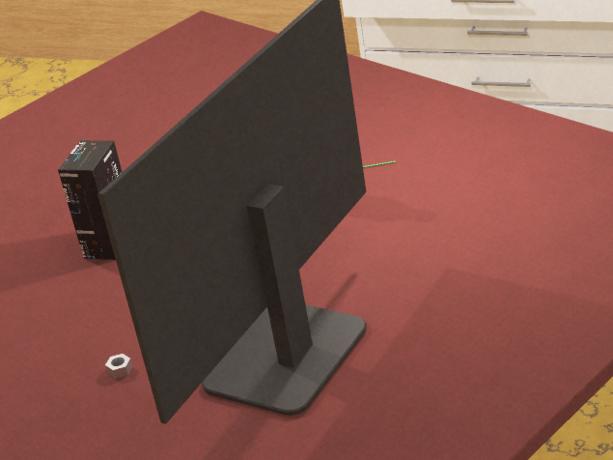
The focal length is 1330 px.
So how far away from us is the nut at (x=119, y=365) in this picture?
195 centimetres

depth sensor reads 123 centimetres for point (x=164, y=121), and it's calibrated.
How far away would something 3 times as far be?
369 centimetres

